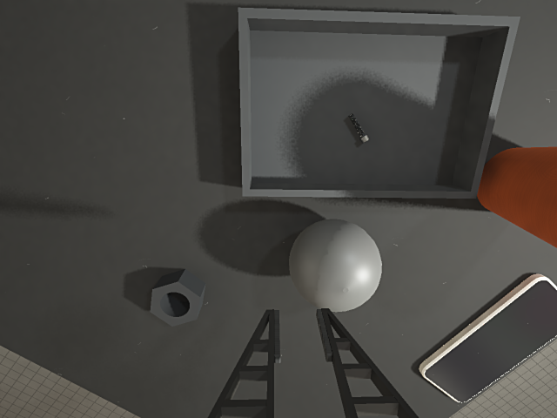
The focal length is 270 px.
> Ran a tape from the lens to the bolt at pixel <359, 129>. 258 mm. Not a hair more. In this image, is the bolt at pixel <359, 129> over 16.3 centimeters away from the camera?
yes
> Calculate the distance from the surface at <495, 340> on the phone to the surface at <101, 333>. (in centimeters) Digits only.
48.7
